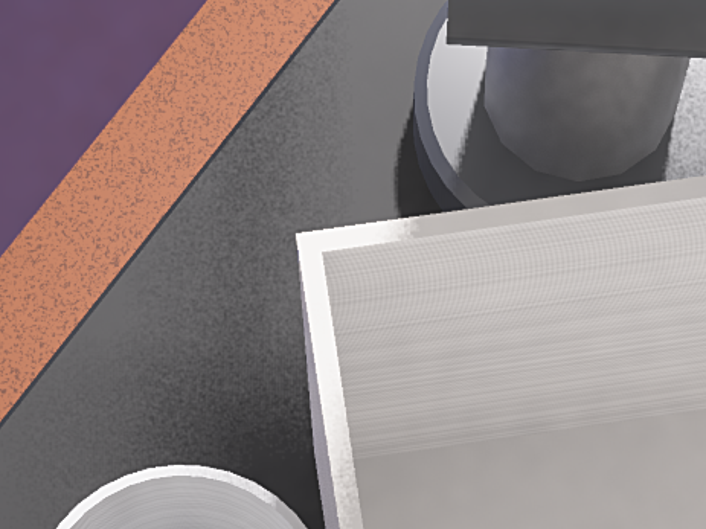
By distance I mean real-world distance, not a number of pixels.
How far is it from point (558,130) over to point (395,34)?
11 cm.
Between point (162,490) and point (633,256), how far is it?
17 cm.
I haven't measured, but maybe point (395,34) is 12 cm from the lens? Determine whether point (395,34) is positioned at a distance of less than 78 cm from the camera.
No.
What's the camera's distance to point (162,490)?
87 cm.
